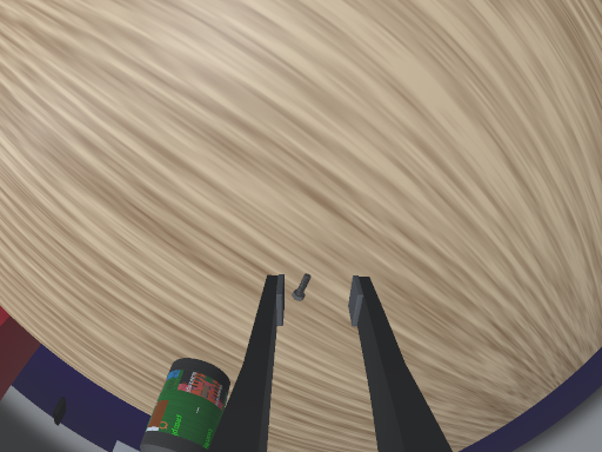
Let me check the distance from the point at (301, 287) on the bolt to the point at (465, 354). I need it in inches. about 7.3 inches
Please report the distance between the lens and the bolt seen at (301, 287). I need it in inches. about 7.5 inches
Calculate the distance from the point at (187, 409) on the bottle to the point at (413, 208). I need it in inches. about 9 inches
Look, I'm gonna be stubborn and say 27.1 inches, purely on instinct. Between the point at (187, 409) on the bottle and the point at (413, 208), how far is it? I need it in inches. about 9 inches
